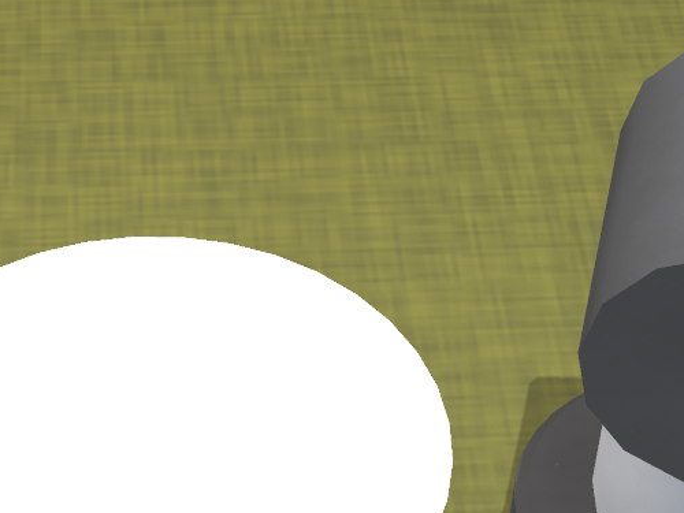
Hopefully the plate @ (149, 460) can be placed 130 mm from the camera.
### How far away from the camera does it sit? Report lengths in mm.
around 830 mm

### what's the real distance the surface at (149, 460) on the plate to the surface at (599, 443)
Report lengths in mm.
around 163 mm

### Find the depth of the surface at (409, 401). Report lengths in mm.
around 842 mm

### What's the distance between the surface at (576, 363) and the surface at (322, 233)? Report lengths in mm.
around 118 mm

